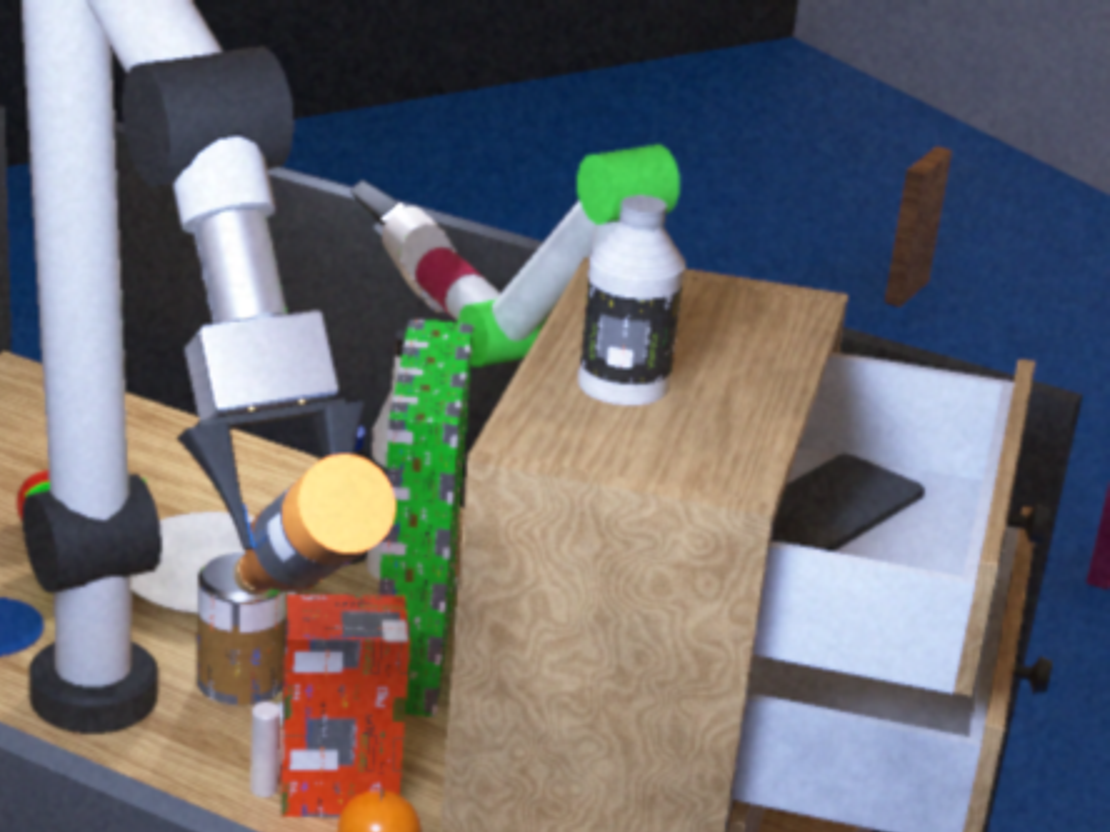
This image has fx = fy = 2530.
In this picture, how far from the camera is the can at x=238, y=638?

The camera is separated from the can at x=238, y=638 by 2.05 m.

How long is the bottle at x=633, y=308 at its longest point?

The true length of the bottle at x=633, y=308, not its pixel size, is 0.14 m.

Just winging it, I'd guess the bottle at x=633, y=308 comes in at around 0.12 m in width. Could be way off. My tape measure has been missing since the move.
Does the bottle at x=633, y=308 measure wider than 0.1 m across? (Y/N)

N

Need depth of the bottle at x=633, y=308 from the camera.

The depth of the bottle at x=633, y=308 is 1.71 m.

